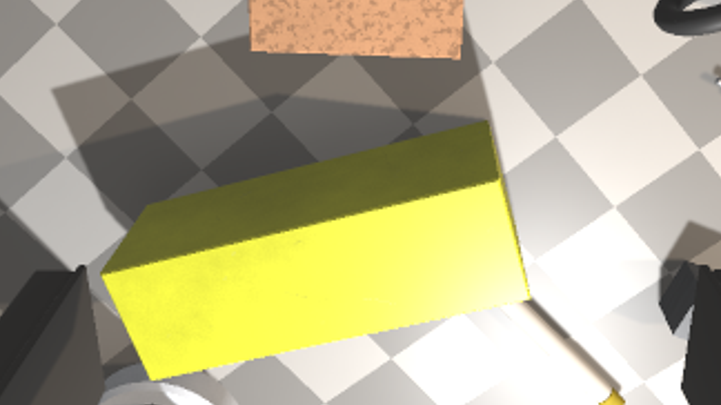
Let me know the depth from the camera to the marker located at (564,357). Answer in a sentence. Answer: The marker located at (564,357) sits about 429mm away.
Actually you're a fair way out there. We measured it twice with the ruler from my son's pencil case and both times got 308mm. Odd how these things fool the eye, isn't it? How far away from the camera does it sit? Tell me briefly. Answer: 308mm from the camera.
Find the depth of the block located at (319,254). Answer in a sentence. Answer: It's 250mm away.
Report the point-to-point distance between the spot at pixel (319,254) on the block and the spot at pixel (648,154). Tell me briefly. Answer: Straight line: 119mm.
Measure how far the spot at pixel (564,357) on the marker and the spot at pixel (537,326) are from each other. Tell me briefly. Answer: 17mm
